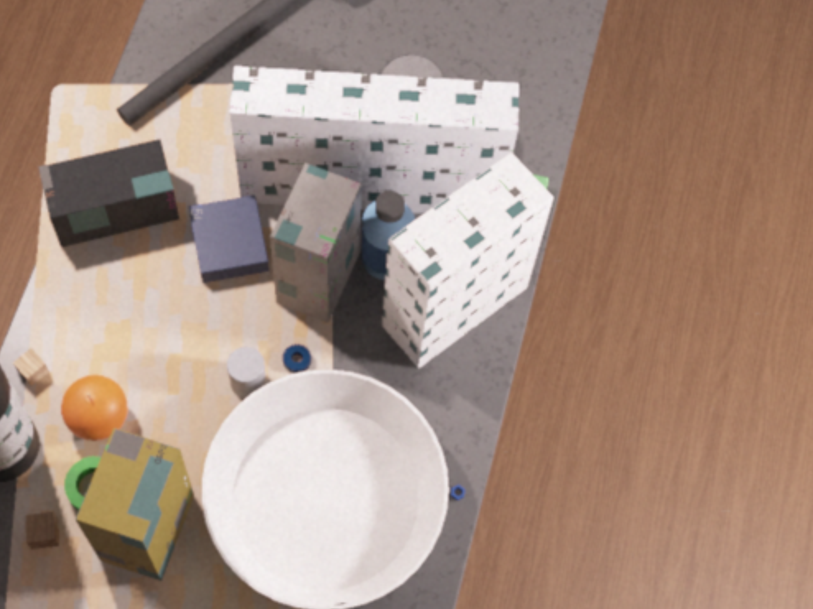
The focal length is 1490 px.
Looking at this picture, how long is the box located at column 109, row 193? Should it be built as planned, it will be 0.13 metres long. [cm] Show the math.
Distance ≈ 155.2 cm
Opposite edges: (48, 207), (170, 179)
Apparent size = sqrt((170 - 48)^2 + (207 - 179)^2) = 125 px
Actual size = distance * apparent size / focal length = 155.2 * 125 / 1490 = 13.0 cm
